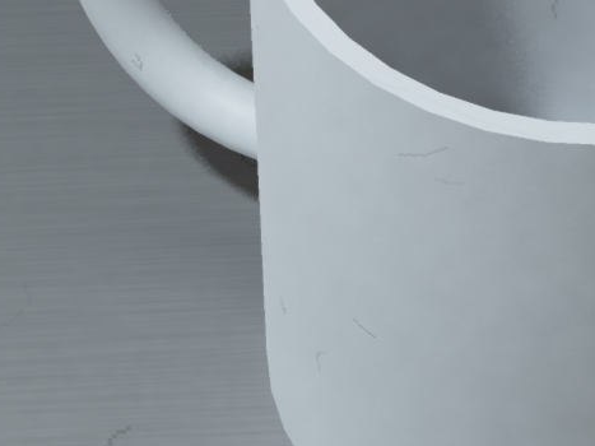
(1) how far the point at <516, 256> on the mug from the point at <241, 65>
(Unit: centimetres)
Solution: 12.2cm.
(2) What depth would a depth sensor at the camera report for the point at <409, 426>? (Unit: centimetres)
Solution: 39.2cm.
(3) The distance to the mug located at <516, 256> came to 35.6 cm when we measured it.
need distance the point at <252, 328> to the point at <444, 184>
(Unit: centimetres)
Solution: 9.5cm.
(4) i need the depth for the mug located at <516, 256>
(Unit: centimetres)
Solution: 35.6cm.
